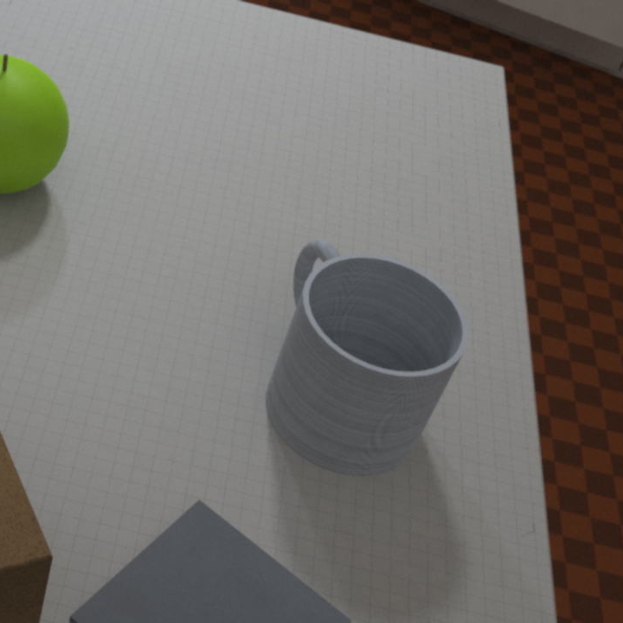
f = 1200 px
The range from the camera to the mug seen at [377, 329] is 660 mm.
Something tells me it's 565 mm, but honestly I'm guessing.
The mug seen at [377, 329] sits 660 mm from the camera.
